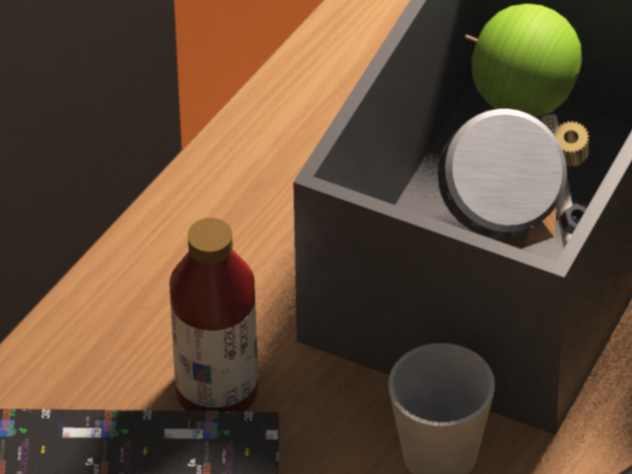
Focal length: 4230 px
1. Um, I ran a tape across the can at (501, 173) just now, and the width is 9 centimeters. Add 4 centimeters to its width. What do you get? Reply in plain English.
That would be 13 centimeters.
